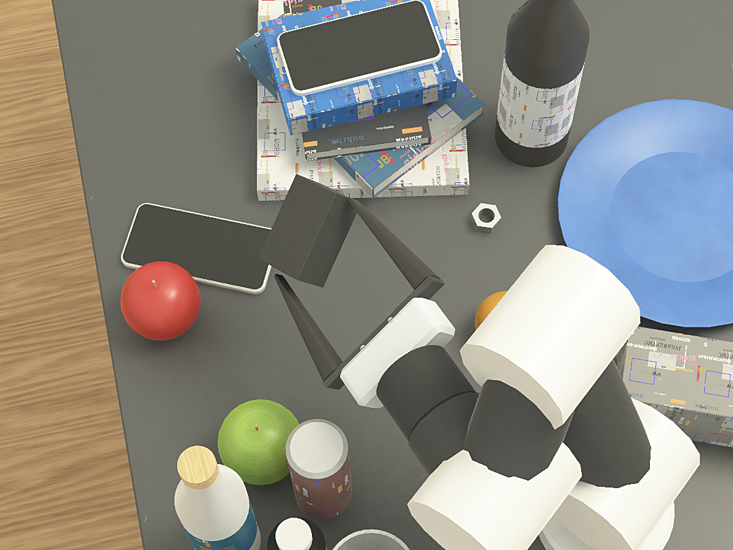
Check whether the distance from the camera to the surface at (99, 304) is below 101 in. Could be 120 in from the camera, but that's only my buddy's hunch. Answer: Yes
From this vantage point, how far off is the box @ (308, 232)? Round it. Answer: 49 in
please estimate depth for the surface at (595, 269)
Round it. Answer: 42 in
